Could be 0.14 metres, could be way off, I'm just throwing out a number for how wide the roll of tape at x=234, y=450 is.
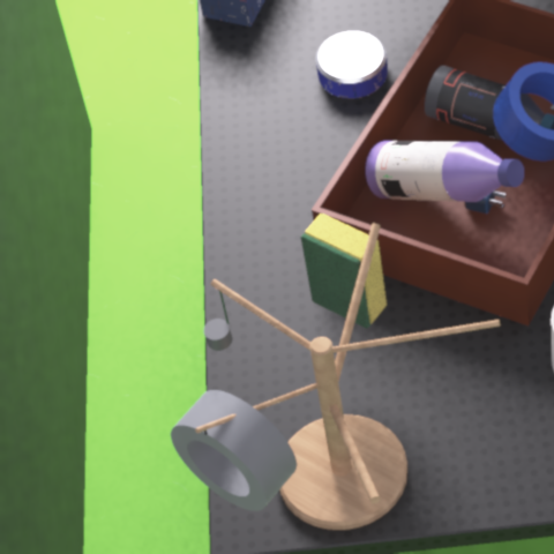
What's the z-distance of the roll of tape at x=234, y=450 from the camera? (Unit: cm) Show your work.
Physical size ≈ 11.3 cm
Opposite edges: (189, 409), (278, 490)
Size in pixels = √((278 − 189)² + (490 − 409)²) = 120 px
Focal length ≈ 2020 px
Depth = focal length × physical size ÷ size in pixels = 2020 × 11.3 ÷ 120 = 190.2 cm
